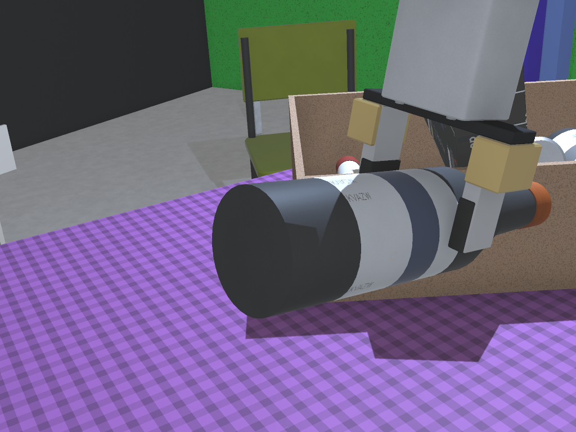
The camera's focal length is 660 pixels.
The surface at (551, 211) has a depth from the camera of 56.4 cm.
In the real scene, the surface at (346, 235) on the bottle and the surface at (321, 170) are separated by 57.1 cm, point to point.
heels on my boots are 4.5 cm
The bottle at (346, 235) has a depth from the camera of 28.9 cm.
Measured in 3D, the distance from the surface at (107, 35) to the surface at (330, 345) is 429.9 cm.
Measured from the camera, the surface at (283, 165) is 213.2 cm away.
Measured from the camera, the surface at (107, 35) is 443.1 cm away.
